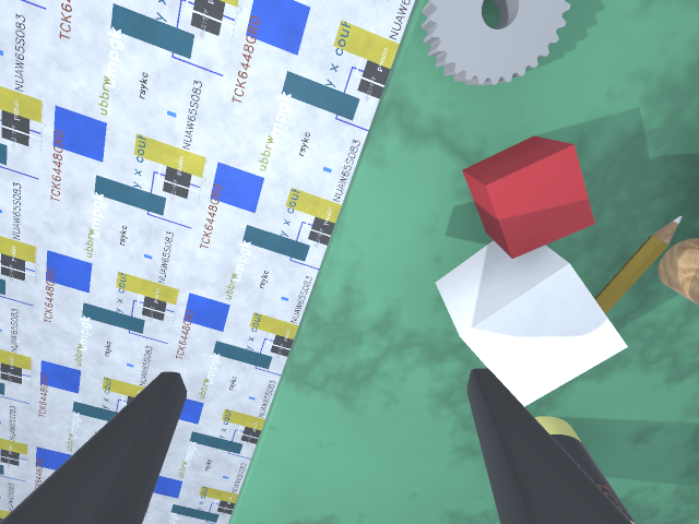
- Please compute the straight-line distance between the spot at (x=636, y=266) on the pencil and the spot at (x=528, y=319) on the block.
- My estimate is 3.4 in.
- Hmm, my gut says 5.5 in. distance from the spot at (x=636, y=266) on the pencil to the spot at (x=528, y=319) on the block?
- 3.4 in
